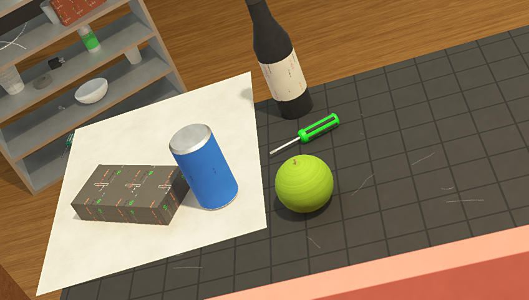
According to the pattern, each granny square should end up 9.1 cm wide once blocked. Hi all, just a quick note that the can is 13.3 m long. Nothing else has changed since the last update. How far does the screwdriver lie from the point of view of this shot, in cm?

Approximately 110 cm.

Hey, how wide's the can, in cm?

Approximately 6.3 cm.

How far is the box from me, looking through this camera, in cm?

Approximately 109.3 cm.

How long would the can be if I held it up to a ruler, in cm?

It looks closer to 13.3 cm, so I'd double-check that 13.3 m.

